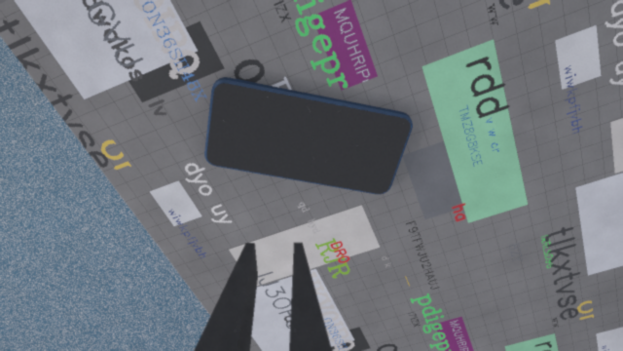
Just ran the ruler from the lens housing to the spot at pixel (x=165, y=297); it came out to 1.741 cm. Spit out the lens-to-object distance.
Roughly 1.741 m. The 1.741 cm figure must have the wrong number or unit.

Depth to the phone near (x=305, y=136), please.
about 0.365 m

